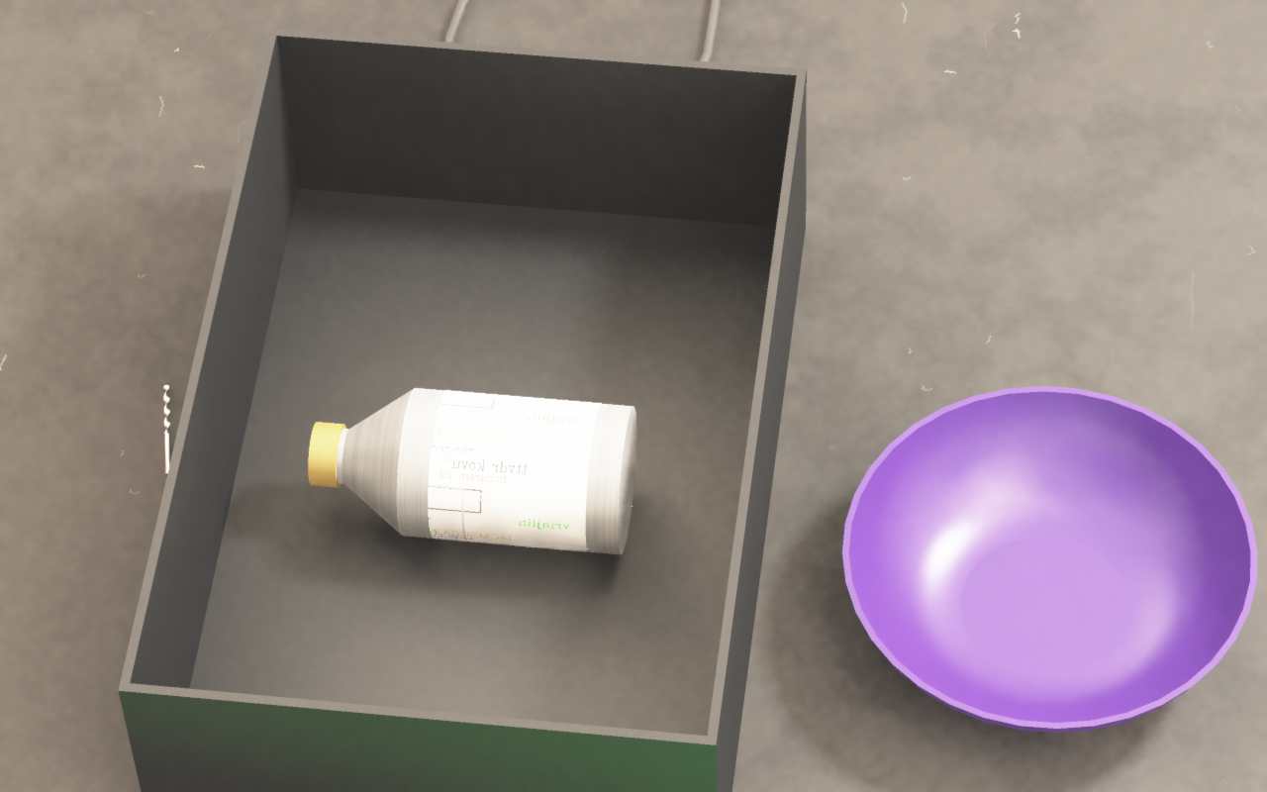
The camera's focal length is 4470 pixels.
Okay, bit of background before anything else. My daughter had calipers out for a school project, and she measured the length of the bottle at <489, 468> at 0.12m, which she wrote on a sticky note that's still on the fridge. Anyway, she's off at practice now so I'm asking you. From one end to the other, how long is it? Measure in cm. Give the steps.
Real size ≈ 12.0 cm (from the question)
No estimate is needed, so the answer is 12.0 cm.
